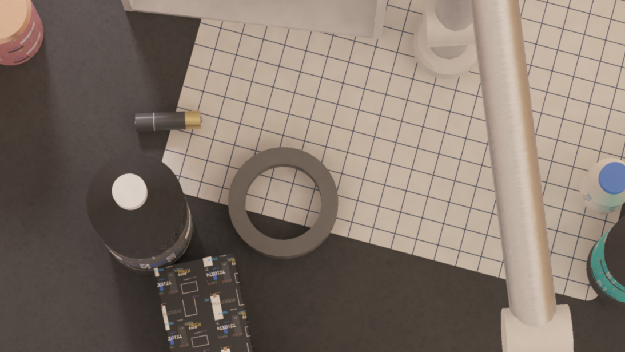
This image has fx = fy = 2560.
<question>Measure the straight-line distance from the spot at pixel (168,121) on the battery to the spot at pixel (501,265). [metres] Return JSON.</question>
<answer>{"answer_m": 0.36}</answer>
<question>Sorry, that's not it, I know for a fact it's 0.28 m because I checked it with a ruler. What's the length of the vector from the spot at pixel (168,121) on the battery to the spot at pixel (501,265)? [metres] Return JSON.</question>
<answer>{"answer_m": 0.28}</answer>
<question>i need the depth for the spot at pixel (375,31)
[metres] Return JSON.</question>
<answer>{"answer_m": 1.96}</answer>
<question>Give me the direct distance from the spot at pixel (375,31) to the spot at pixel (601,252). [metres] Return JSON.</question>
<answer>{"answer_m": 0.25}</answer>
